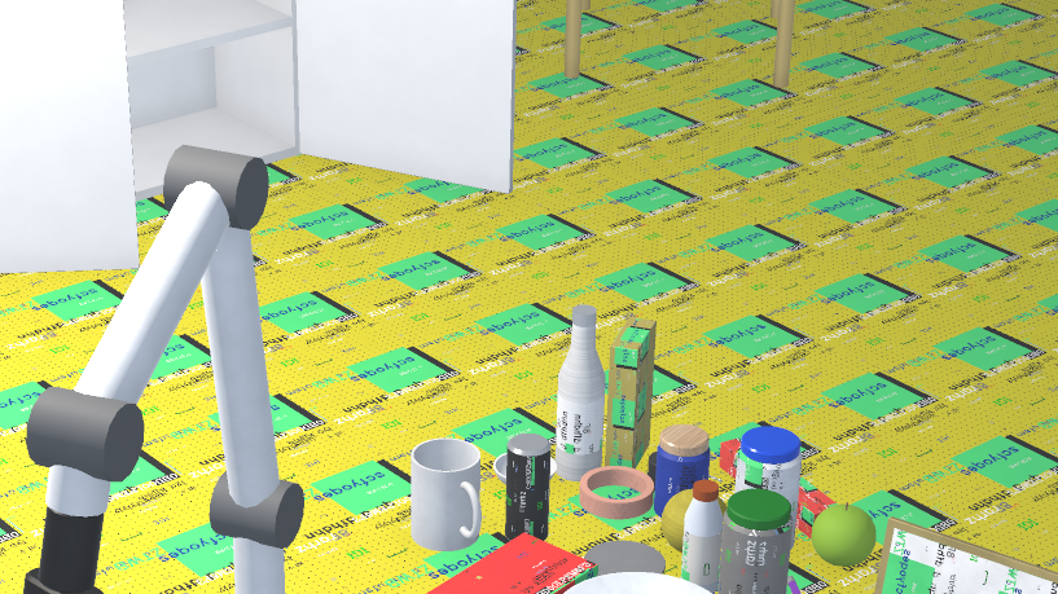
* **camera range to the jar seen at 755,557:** 2.71 meters
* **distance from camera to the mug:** 2.87 meters
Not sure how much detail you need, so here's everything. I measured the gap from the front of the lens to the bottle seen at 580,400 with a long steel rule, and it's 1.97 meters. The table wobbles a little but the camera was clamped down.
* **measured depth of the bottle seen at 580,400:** 1.97 meters
